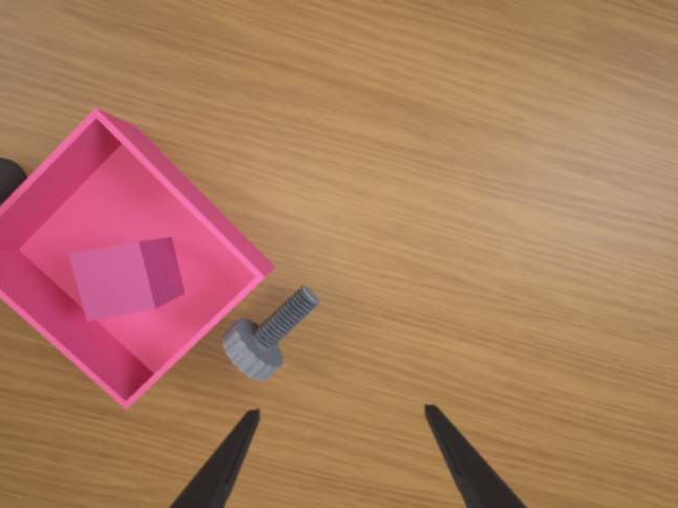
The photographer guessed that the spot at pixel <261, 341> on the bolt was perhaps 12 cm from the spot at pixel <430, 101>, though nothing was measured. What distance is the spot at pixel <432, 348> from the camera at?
Around 23 cm.
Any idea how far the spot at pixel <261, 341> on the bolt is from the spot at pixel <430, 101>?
It's about 18 cm.
